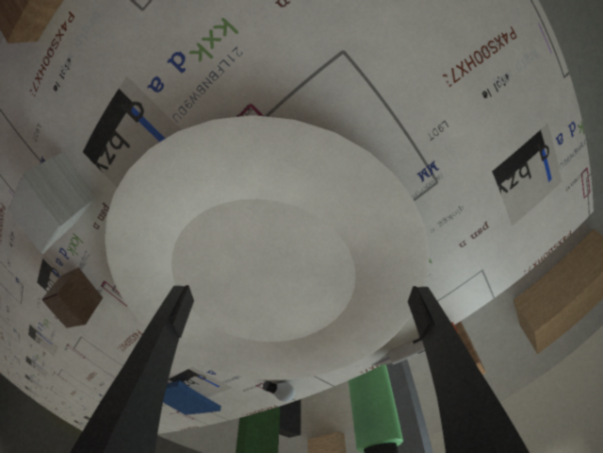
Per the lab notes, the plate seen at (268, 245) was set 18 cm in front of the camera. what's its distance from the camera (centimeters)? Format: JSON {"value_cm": 18}
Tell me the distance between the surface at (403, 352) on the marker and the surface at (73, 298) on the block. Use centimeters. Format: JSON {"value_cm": 30.5}
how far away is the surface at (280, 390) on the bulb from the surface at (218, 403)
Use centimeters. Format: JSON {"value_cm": 12.5}
